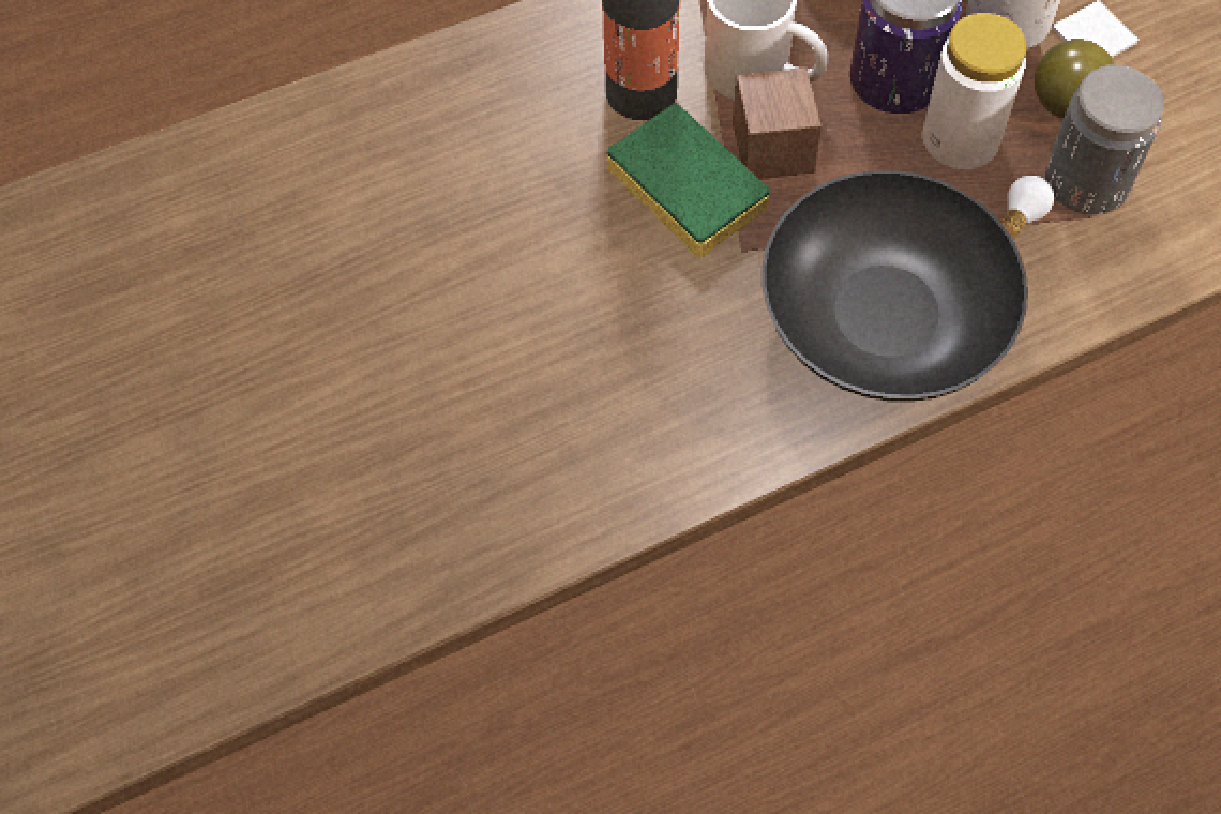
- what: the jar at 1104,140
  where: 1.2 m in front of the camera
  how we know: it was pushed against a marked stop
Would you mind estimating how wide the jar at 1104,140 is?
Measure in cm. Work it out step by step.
Depth ≈ 120.0 cm, as given
Edge pixels: (1063, 123), (1145, 156)
Size in pixels = √((1145 − 1063)² + (156 − 123)²) = 88 px
Focal length ≈ 1610 px
Physical size = depth × size in pixels ÷ focal length = 120.0 × 88 ÷ 1610 = 6.6 cm
